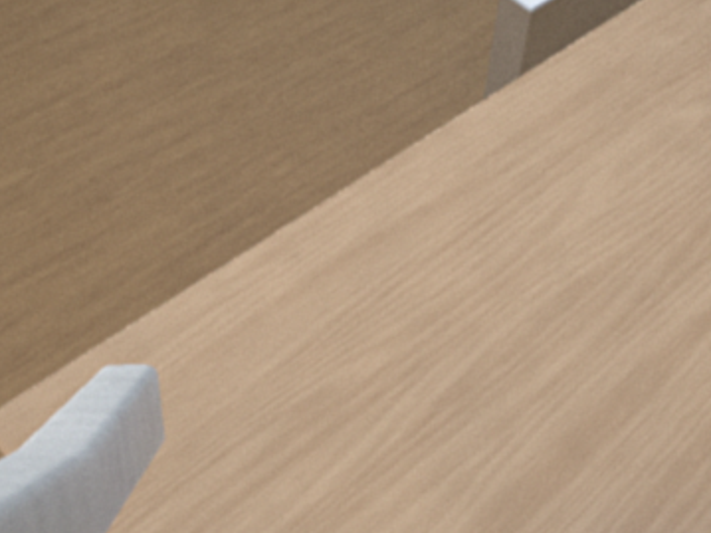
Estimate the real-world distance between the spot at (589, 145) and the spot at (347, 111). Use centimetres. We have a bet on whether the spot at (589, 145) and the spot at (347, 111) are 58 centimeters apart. roughly 123.3 centimeters
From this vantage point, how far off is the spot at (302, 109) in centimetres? roughly 161.6 centimeters
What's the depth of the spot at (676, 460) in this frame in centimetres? roughly 31.6 centimeters
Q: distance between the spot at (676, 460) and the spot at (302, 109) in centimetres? roughly 137.2 centimeters
